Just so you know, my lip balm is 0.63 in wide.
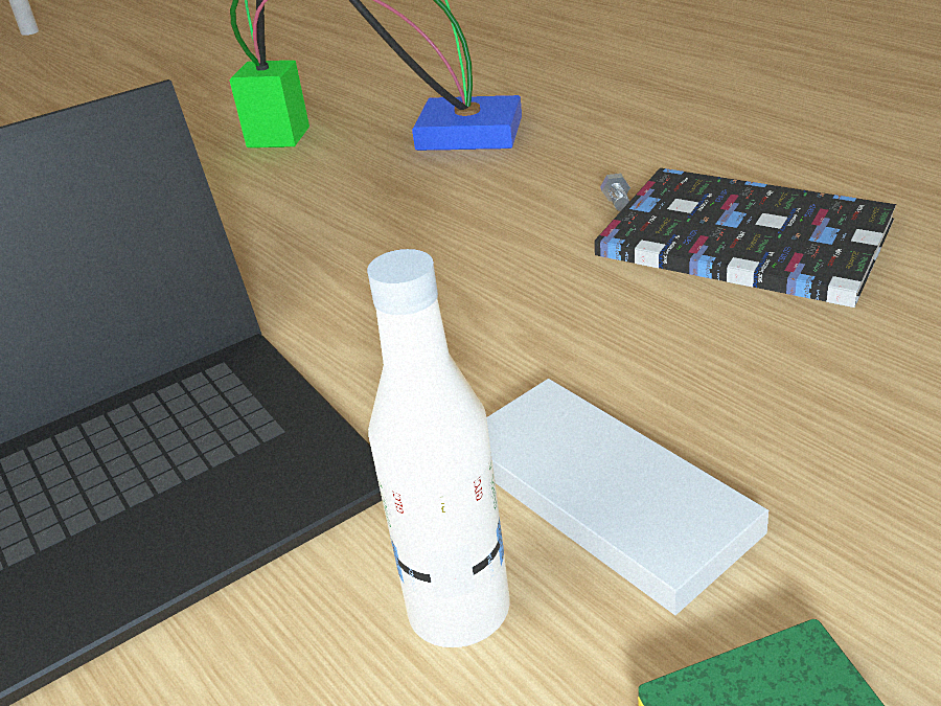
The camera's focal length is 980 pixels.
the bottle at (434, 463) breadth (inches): 2
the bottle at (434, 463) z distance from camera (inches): 19
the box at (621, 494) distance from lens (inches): 24
